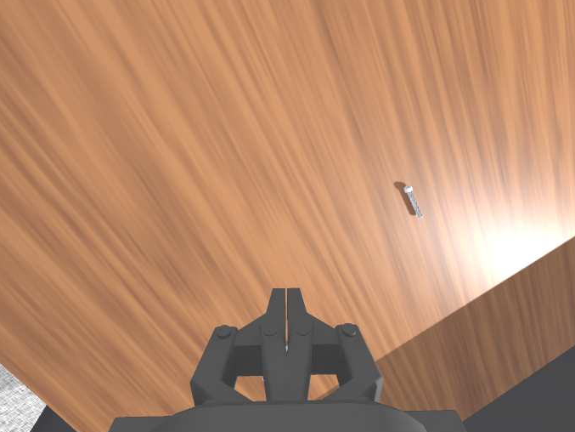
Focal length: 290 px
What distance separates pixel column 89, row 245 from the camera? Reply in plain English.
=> Pixel column 89, row 245 sits 18.9 cm from the camera.
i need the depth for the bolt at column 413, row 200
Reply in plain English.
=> The camera is separated from the bolt at column 413, row 200 by 23.3 cm.
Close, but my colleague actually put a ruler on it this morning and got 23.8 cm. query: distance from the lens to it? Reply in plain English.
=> Measured from the camera, the bolt at column 413, row 200 is 23.8 cm away.
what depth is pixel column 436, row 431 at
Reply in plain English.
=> Seen from the camera, pixel column 436, row 431 lies at a depth of 7.4 cm.
